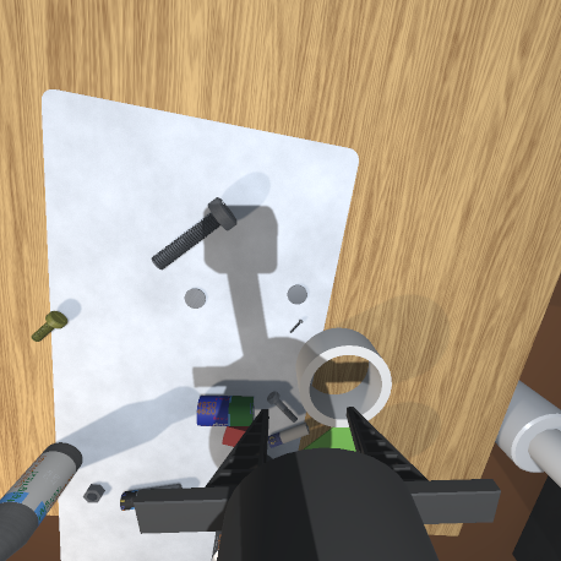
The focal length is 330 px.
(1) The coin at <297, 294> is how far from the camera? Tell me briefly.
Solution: Close to 358 mm.
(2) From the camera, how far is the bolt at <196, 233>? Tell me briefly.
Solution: I'd estimate 321 mm.
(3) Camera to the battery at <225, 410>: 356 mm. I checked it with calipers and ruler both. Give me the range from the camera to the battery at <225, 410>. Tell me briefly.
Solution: The stated value is 356 mm.
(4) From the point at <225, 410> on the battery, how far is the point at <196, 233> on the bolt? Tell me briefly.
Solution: I get 191 mm.
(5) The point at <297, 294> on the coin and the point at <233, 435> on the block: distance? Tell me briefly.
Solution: I get 184 mm.
